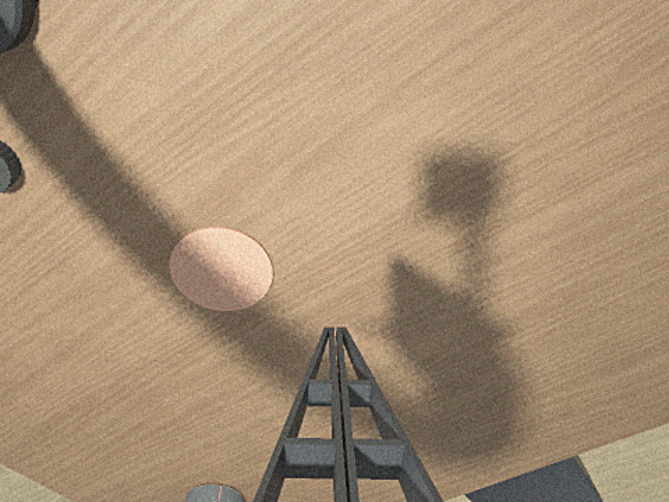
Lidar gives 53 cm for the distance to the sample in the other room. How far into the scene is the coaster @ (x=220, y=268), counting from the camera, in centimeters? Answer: roughly 42.7 cm
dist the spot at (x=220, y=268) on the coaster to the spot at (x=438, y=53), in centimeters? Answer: roughly 26.3 cm
